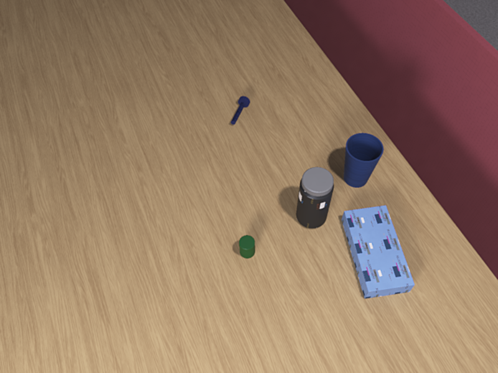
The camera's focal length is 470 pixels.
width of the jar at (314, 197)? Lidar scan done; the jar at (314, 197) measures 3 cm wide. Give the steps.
True size ~ 3.0 cm (from the question)
No estimate is needed, so the answer is 3.0 cm.
